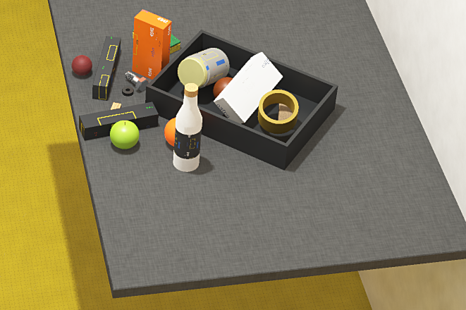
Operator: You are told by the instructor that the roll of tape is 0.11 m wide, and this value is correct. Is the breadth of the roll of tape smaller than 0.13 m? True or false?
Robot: true
